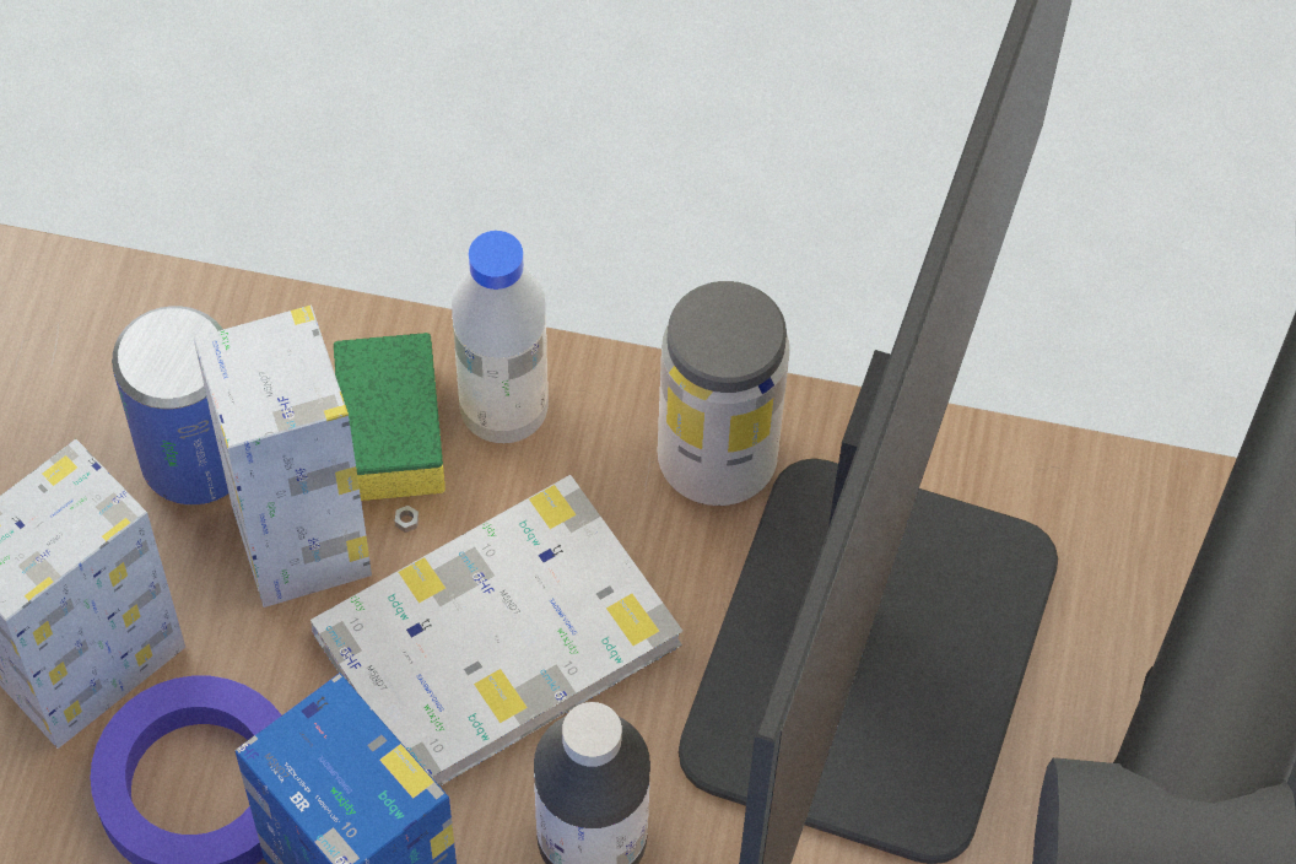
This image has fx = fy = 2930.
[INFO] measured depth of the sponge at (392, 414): 1.7 m
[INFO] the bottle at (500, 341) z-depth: 1.63 m
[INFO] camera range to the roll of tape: 1.62 m
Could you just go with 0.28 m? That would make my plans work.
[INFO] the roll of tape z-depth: 1.62 m
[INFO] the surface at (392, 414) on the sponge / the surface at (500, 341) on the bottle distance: 0.1 m
